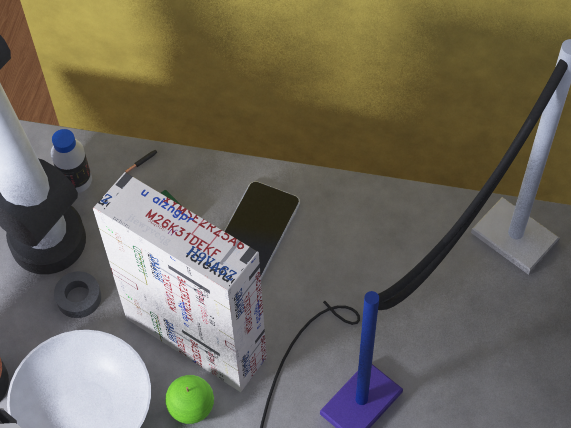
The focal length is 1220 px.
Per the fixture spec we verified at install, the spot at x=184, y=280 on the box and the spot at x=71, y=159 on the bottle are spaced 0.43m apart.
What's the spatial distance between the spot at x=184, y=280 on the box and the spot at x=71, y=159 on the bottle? 0.43m.
